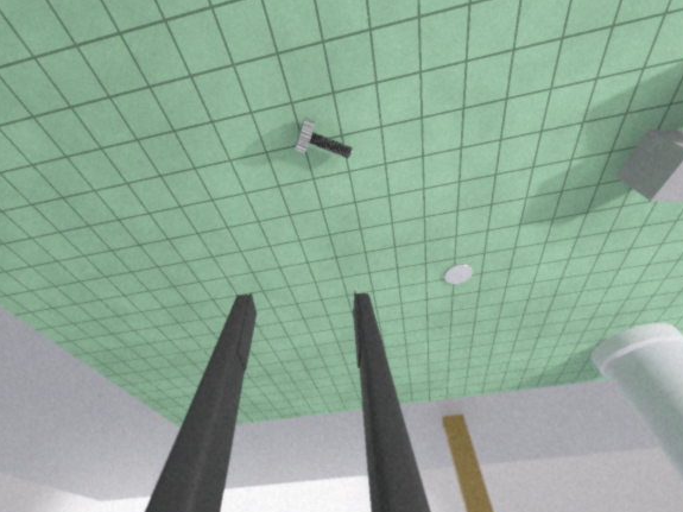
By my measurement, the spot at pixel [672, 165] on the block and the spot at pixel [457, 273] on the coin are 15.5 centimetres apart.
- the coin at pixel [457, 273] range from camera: 29.7 centimetres
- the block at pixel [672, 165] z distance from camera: 20 centimetres
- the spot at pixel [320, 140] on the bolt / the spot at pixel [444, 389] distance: 40.6 centimetres
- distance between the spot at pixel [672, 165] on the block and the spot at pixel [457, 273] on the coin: 15.5 centimetres
